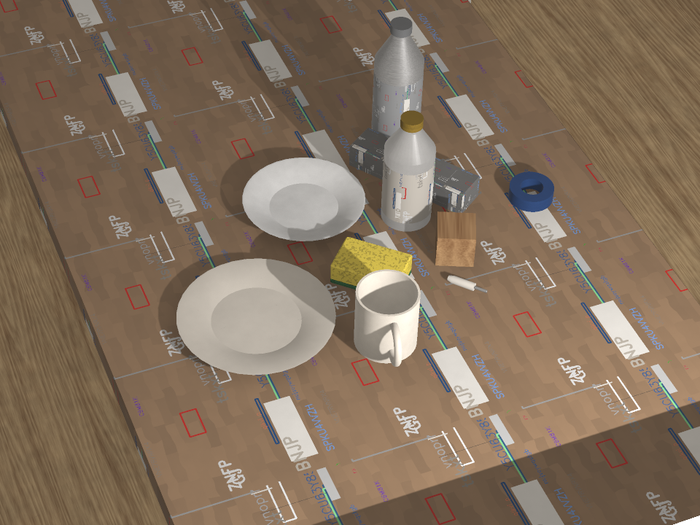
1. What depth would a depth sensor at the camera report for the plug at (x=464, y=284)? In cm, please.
About 219 centimetres from the camera.
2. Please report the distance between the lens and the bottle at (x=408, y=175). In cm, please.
The depth is 220 centimetres.
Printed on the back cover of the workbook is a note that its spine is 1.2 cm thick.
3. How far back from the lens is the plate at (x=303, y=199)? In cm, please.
231 centimetres or so.
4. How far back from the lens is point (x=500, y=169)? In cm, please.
About 237 centimetres from the camera.
